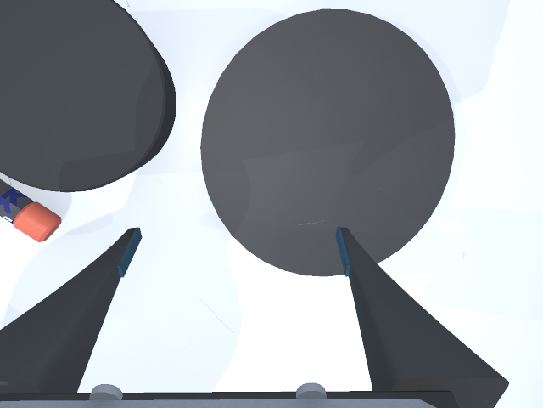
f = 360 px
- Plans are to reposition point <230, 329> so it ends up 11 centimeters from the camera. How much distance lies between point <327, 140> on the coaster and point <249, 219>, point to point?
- 4 centimeters
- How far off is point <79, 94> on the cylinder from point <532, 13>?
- 16 centimeters
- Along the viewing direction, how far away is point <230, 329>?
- 15 centimeters
